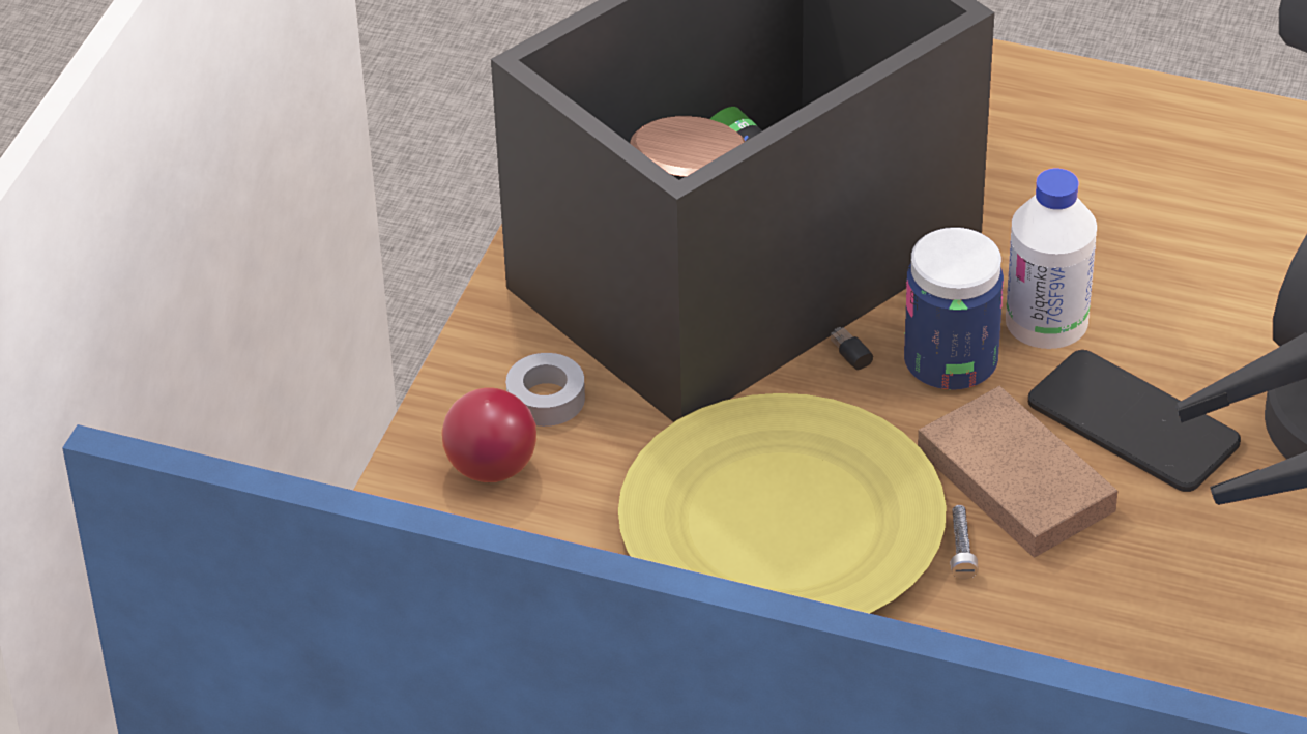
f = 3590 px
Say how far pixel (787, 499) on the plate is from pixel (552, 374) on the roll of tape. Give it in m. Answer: 0.21m.
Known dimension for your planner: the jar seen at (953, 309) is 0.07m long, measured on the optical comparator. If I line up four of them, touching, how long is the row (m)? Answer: 0.28m.
